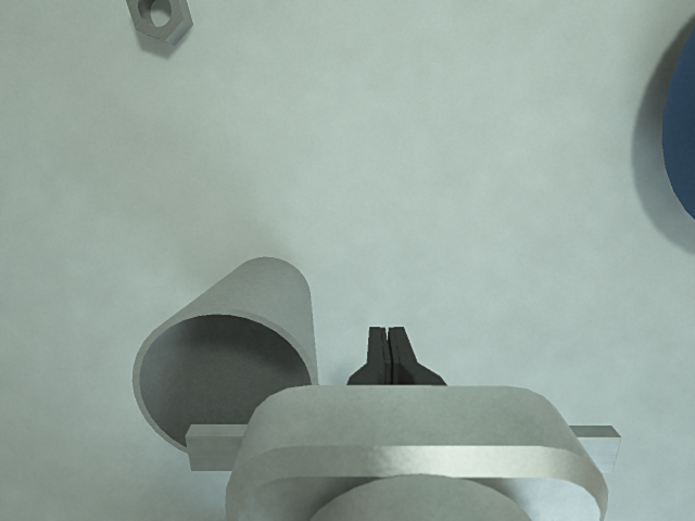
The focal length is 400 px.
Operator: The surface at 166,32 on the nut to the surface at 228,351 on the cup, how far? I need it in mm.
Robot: 176mm
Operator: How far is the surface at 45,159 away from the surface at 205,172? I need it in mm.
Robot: 94mm
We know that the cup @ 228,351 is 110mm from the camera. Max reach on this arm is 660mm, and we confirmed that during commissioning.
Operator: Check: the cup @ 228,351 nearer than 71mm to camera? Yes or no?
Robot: no
